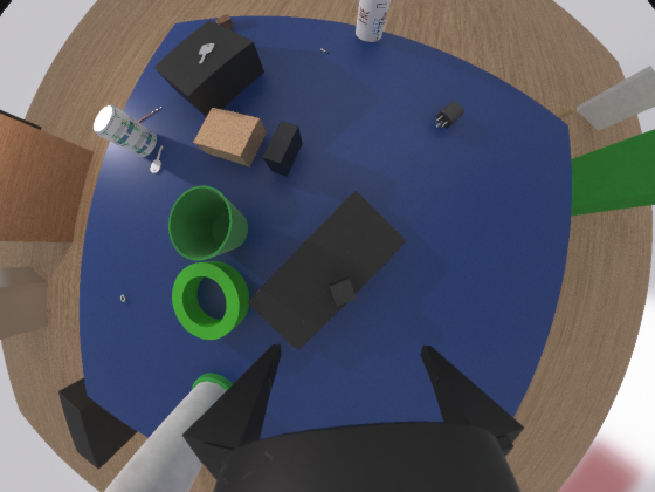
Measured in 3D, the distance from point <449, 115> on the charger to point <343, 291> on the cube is 33.4 cm.
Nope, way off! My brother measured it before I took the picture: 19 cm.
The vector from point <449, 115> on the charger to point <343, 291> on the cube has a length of 19 cm.
